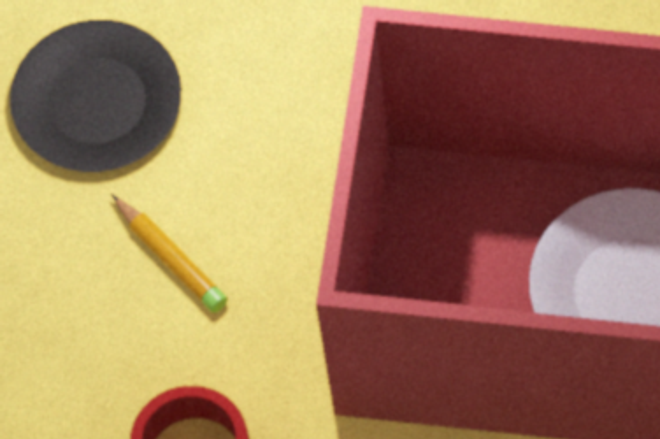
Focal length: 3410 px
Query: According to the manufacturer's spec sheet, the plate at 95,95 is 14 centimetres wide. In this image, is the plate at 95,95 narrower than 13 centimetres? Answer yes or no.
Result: No
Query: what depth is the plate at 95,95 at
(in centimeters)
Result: 281
